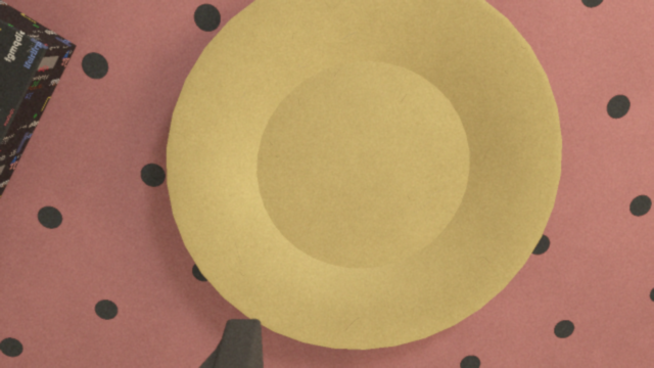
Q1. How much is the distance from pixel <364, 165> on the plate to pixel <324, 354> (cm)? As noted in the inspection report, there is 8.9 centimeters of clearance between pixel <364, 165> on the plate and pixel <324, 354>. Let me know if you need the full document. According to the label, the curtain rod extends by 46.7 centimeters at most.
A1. 8.9 centimeters

